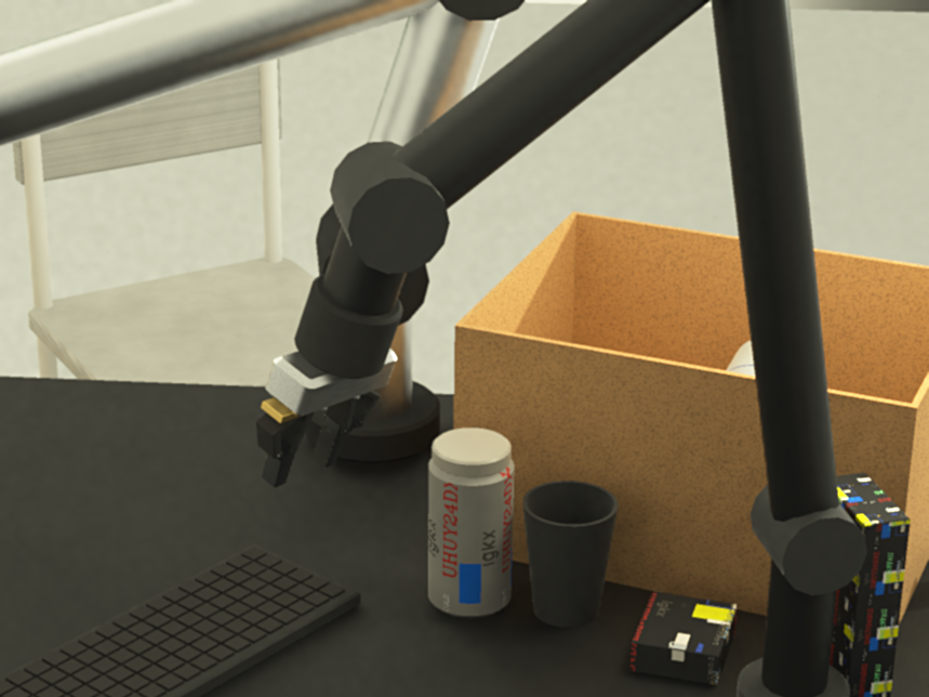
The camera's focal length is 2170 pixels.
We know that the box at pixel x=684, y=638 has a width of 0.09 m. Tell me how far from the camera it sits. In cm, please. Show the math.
Physical span ≈ 9.0 cm (as stated)
Opposite edges: (637, 629), (730, 645)
Apparent span = √((730 − 637)² + (645 − 629)²) = 94 px
Distance from the camera = focal length × physical span / apparent span = 2170 × 9.0 / 94 = 207.8 cm
